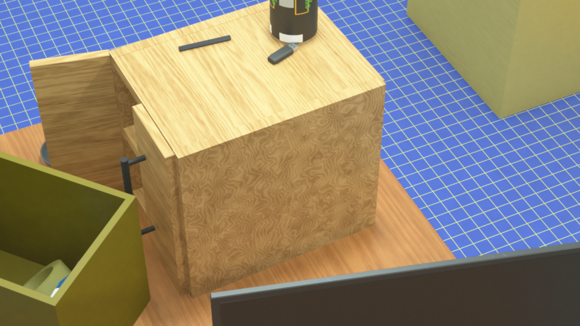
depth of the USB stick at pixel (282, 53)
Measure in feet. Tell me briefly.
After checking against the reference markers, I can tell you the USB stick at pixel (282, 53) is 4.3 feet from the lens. The USB stick at pixel (282, 53) has a depth from the camera of 4.3 feet.
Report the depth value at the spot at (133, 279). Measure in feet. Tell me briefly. The camera is separated from the spot at (133, 279) by 4.3 feet.
